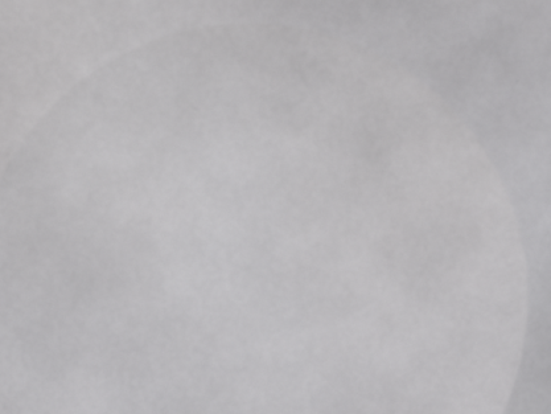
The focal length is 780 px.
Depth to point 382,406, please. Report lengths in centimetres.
I'd say 14.7 cm.
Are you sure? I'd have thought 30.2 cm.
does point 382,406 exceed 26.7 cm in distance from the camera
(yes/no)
no
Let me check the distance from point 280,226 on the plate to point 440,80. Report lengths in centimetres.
It comes to 4 cm.
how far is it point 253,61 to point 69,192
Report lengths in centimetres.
Looks like 4.2 cm.
